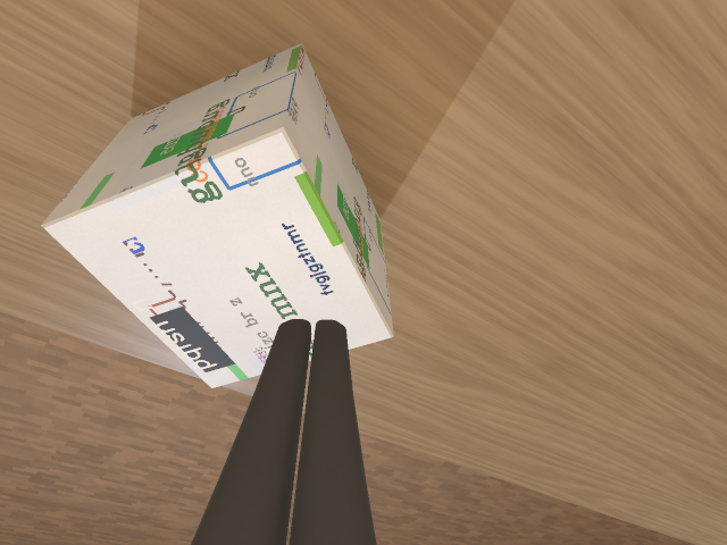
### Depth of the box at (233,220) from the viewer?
About 13.3 cm.

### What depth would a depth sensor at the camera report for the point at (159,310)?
About 15.6 cm.

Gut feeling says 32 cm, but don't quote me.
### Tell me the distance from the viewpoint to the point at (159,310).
About 15.6 cm.

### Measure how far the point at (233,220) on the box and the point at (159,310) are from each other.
About 4.7 cm.

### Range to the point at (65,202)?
About 14 cm.

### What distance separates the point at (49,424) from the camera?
About 156.6 cm.

